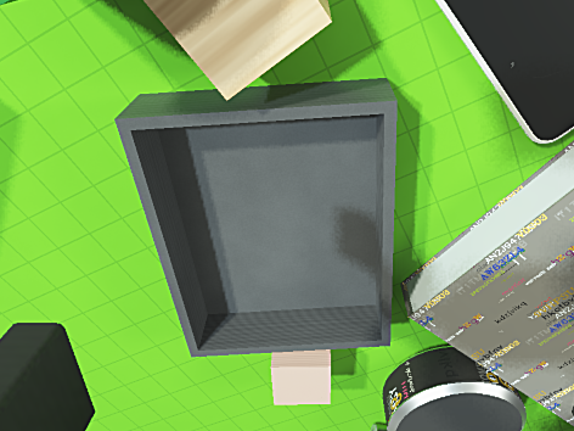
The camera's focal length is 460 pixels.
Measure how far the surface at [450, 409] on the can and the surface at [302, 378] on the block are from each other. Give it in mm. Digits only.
90
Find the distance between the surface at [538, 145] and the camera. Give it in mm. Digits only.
209
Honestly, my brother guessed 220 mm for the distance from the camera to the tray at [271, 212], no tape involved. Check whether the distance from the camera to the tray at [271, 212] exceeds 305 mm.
Nope.
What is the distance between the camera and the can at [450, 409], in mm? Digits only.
261
